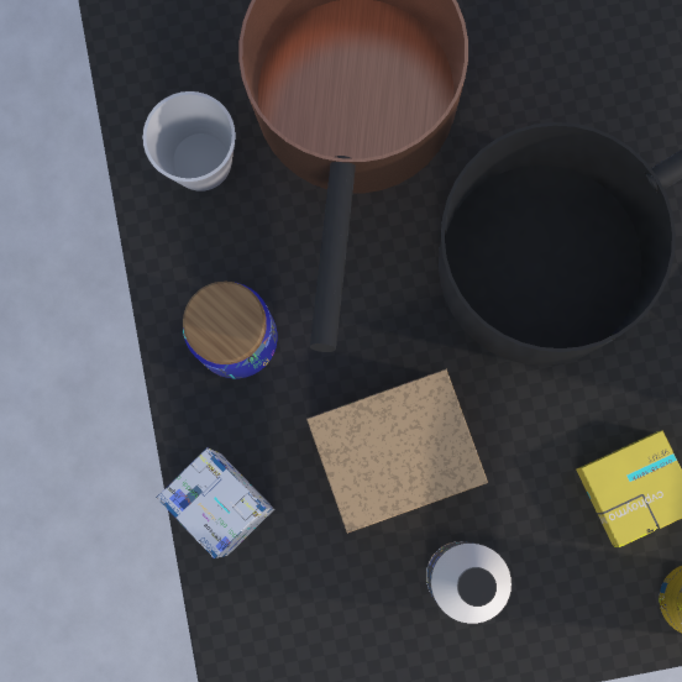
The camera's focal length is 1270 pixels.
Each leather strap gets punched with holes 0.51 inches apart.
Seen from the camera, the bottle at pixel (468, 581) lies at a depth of 38 inches.
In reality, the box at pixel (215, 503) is 3 inches wide.
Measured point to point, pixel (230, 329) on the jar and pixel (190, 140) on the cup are 9 inches apart.
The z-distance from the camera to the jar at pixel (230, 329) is 43 inches.
